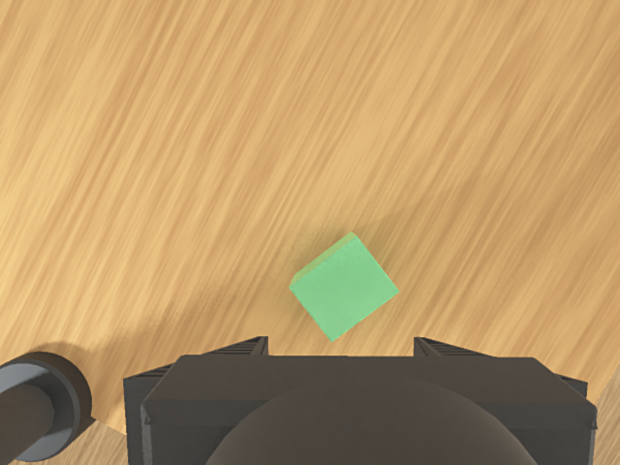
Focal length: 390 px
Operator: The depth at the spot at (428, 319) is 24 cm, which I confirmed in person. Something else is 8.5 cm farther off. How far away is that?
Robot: 32.5 cm.
